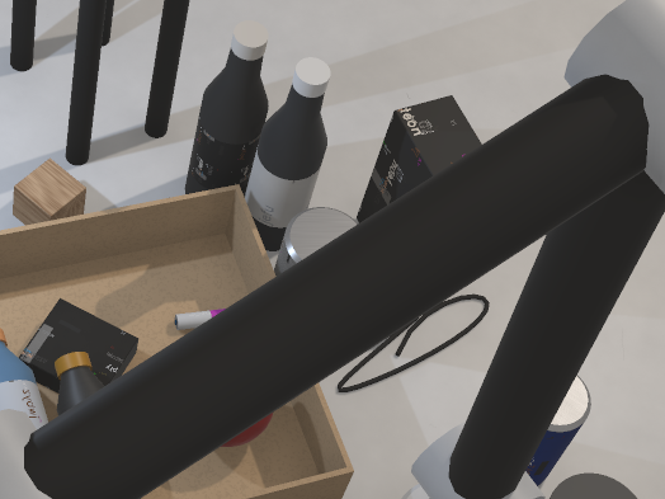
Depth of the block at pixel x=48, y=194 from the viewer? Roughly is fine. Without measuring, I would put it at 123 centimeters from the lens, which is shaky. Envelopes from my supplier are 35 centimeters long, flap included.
150 centimeters
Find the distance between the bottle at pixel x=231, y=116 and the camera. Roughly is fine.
146 centimeters
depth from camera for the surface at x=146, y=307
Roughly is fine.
150 centimeters
